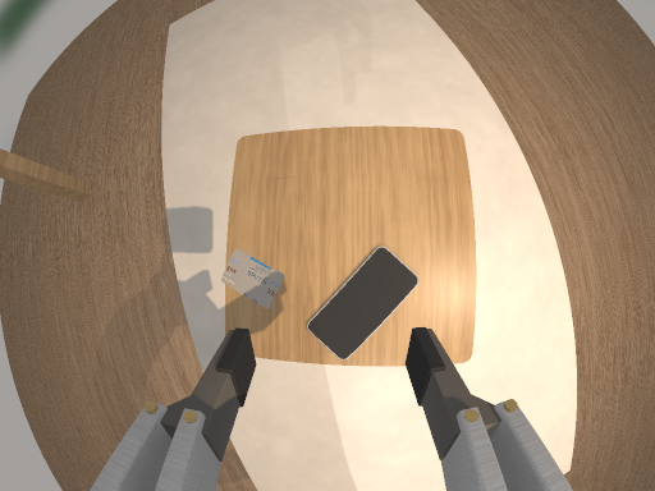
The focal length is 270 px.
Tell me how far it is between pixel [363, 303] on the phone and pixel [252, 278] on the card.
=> Approx. 0.157 metres.
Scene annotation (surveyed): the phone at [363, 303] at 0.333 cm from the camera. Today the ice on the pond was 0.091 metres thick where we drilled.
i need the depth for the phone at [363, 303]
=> That 0.333 cm doesn't fit this picture. I'd estimate 0.333 metres.
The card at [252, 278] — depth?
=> Approx. 0.365 metres.
